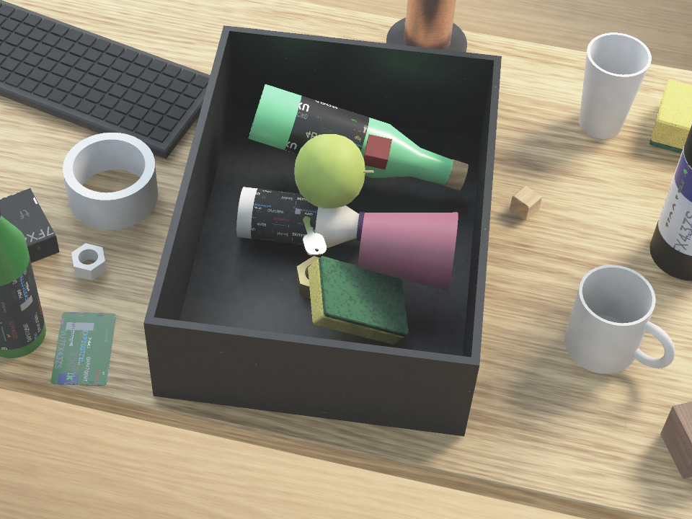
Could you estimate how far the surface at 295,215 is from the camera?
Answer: The camera is 1.35m from the surface at 295,215.
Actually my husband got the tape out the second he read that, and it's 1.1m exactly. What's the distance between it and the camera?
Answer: No need to estimate: it's 1.1m.
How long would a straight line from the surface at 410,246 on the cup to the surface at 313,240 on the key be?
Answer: I get 0.09m.
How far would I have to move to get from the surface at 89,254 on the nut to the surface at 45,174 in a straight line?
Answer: Straight line: 0.11m.
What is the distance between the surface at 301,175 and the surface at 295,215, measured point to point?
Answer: 0.05m
